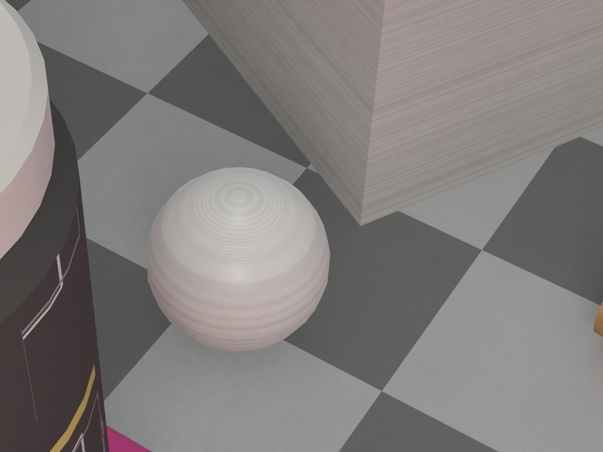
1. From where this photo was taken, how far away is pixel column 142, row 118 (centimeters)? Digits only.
38.9
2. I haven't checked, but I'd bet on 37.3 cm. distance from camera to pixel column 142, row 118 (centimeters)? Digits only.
38.9
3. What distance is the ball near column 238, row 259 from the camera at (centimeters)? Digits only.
30.6
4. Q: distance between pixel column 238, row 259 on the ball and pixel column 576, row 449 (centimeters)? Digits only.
9
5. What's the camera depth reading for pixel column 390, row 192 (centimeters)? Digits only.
36.2
